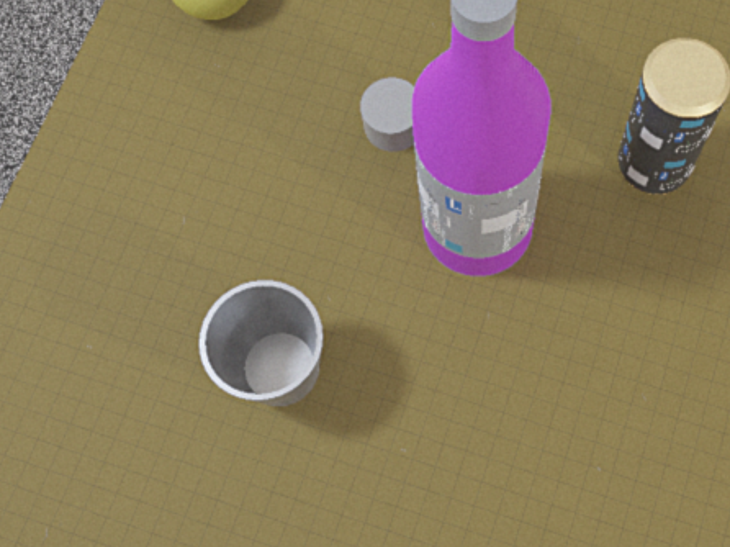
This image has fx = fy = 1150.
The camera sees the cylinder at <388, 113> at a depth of 79.3 centimeters.
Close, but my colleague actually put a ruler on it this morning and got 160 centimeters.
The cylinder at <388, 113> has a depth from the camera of 160 centimeters.
